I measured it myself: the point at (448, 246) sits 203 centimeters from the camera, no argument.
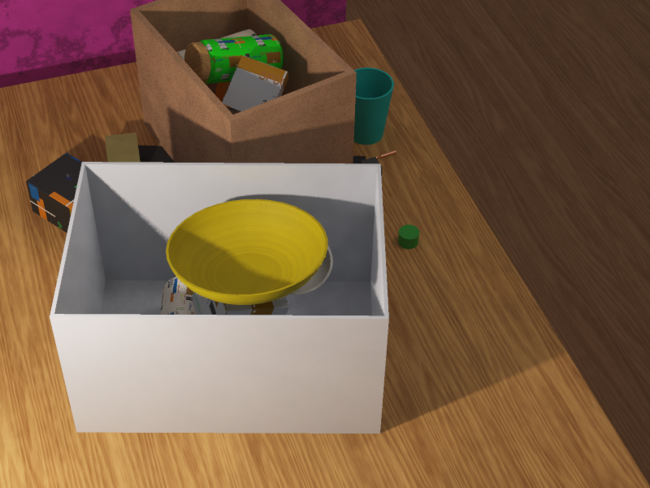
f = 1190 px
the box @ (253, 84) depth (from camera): 199 centimeters.
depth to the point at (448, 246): 203 centimeters.
